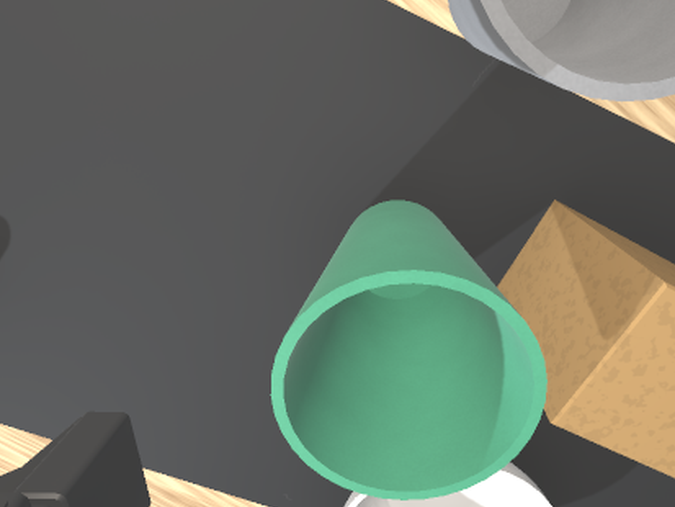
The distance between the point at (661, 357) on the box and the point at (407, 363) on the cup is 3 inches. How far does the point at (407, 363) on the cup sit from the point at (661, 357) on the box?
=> 3 inches
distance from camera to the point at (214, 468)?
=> around 10 inches
